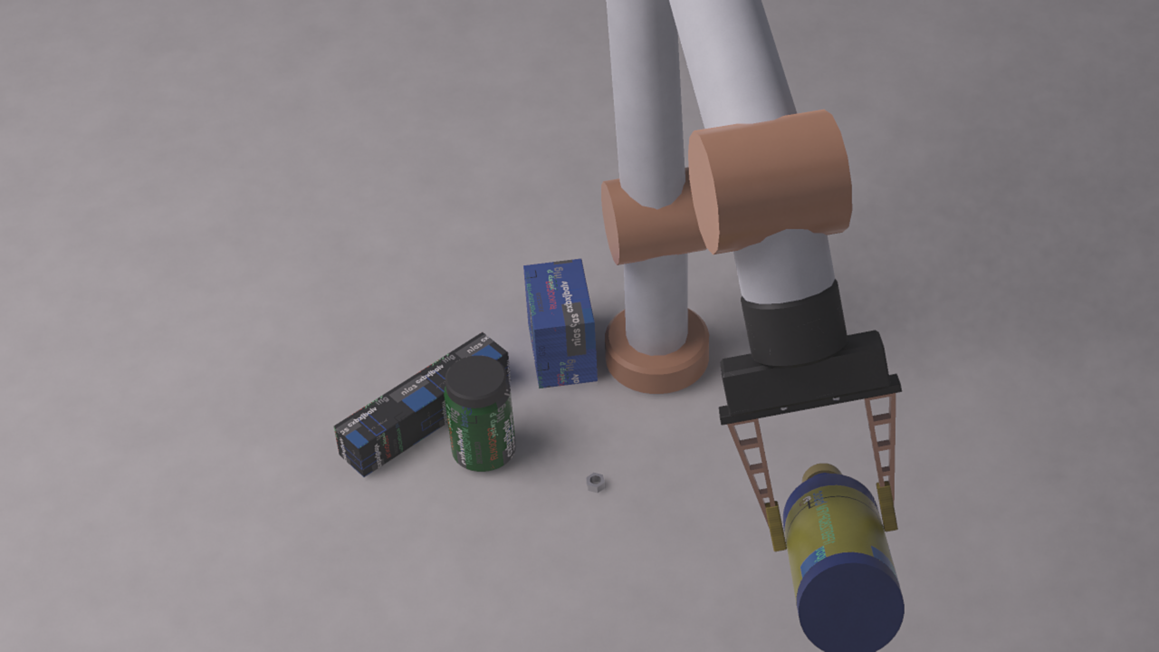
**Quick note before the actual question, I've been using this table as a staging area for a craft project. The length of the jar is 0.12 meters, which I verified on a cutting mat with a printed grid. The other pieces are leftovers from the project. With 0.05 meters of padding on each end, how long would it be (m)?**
0.22 meters

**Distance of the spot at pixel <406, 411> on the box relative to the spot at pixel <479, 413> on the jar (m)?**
0.1 meters

